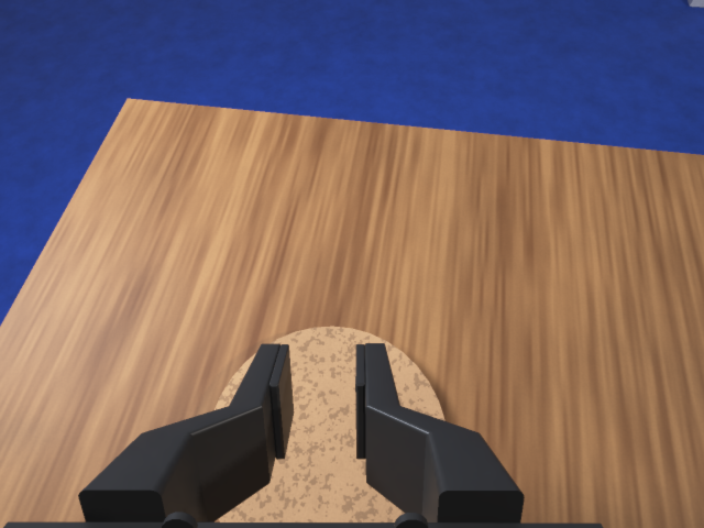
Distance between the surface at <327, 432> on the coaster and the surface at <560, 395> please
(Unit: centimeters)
~9.2 cm
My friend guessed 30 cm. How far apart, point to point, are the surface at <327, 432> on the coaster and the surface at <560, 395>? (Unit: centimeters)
Around 9.2 cm, point to point.
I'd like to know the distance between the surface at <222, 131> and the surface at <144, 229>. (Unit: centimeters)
Roughly 7 cm in a straight line.
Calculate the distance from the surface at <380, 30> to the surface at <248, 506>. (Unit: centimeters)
150.7 cm
